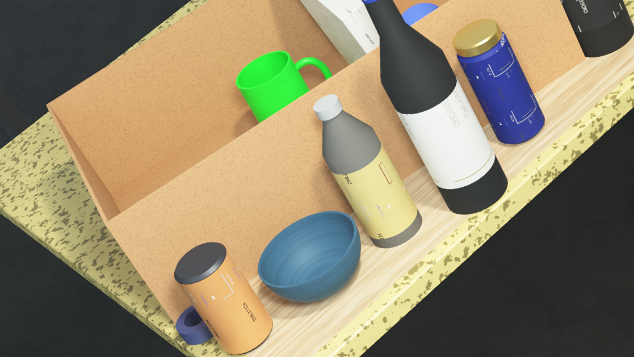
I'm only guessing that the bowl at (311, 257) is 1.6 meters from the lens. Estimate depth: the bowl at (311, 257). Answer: 1.72 meters
